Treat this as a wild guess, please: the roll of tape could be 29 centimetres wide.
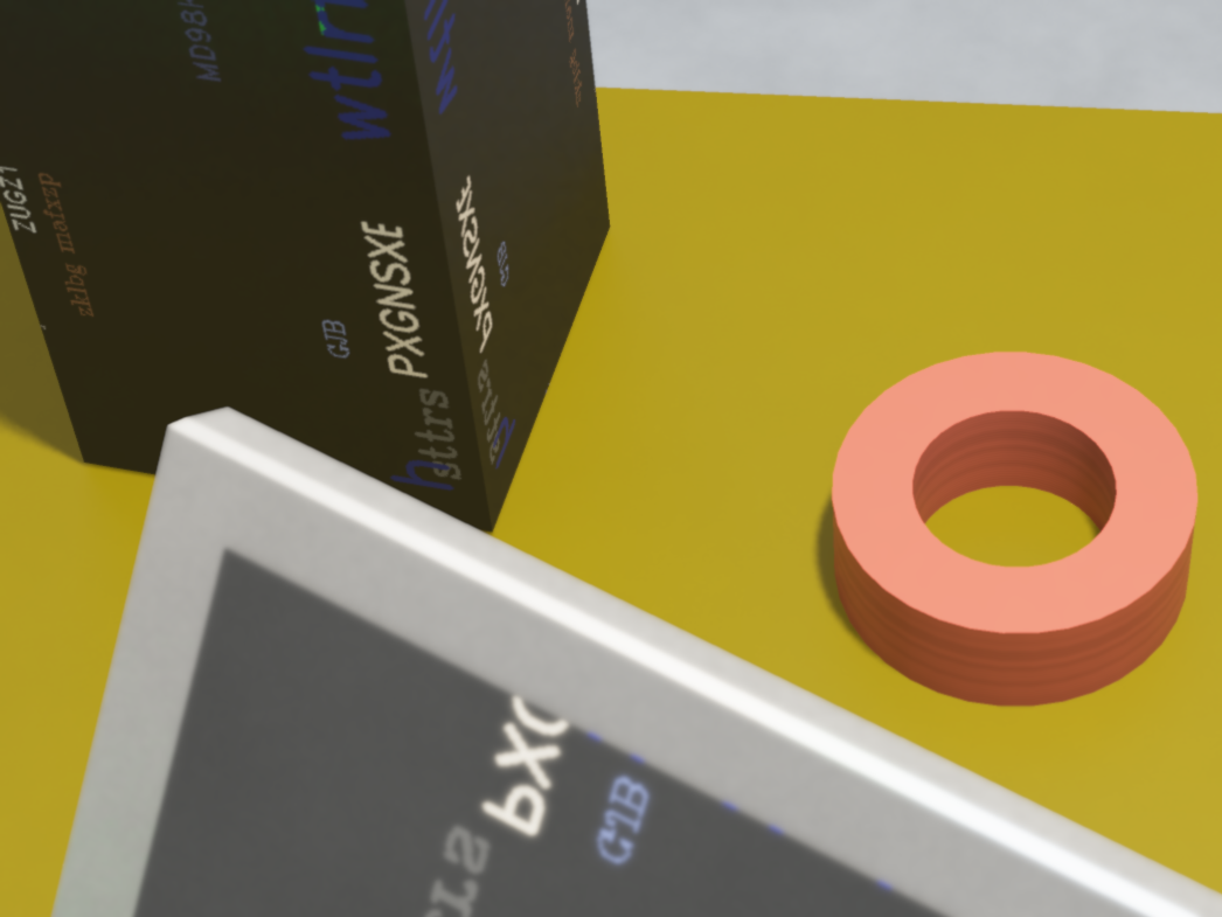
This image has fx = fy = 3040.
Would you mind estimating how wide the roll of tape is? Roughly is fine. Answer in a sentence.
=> My estimate is 6 centimetres.
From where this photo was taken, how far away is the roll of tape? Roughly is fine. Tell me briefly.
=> 46 centimetres from the camera.
